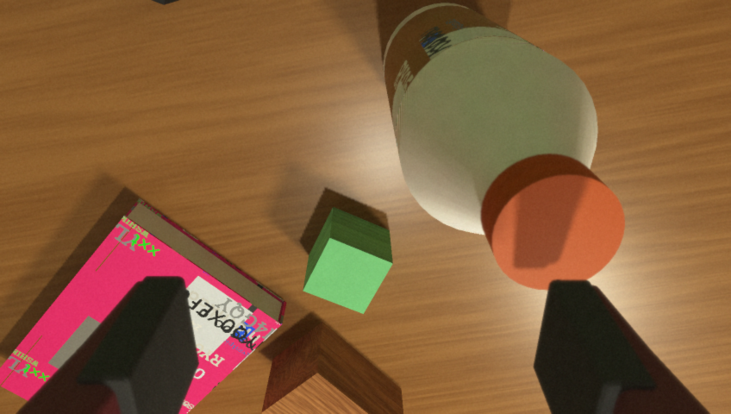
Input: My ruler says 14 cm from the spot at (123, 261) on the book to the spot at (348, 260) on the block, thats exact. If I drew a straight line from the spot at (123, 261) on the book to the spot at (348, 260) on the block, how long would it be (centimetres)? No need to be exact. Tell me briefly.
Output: It's 14 cm, as stated.
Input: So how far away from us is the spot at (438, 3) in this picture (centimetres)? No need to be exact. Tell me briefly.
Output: It's 28 cm away.
